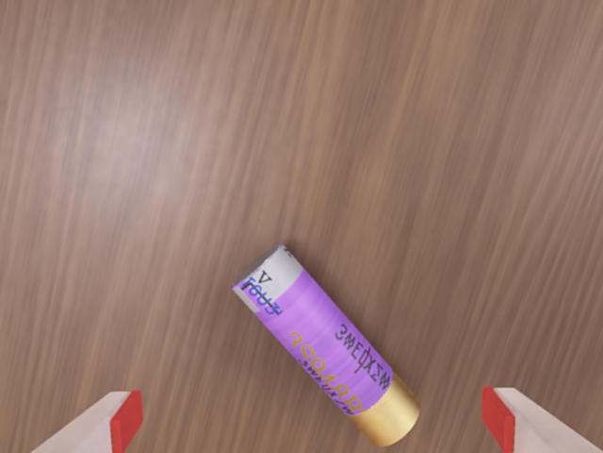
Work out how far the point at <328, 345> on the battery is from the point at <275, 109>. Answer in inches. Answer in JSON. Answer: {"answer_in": 3}
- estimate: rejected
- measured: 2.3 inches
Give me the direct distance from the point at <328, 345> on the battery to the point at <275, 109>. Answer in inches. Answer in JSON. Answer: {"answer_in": 2.3}
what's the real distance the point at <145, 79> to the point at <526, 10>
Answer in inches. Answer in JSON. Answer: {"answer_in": 3.7}
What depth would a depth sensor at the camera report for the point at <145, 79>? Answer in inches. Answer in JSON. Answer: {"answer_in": 4.6}
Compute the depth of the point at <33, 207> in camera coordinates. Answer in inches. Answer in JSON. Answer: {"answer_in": 4.7}
